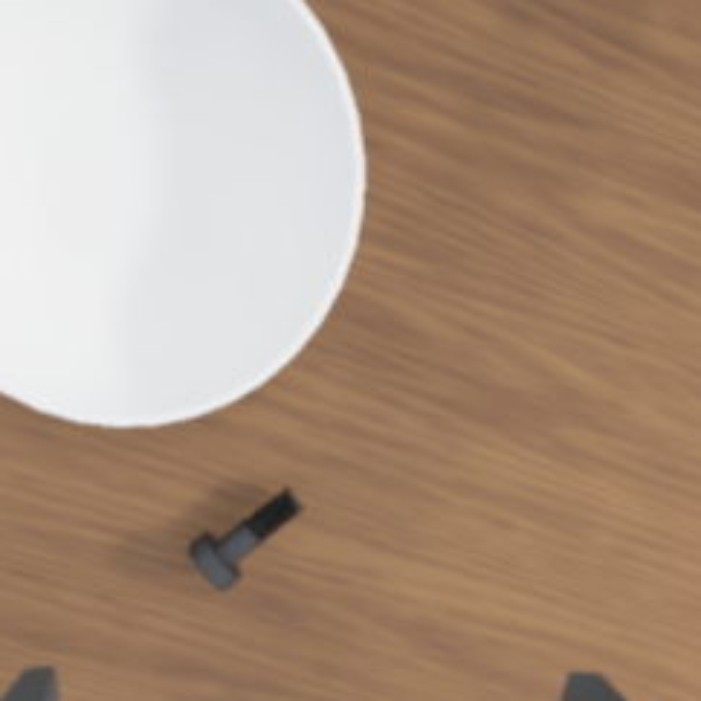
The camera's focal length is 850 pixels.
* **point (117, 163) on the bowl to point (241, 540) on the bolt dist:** 18.5 centimeters.
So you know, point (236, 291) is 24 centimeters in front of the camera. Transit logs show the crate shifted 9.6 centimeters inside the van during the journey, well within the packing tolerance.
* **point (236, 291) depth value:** 24 centimeters.
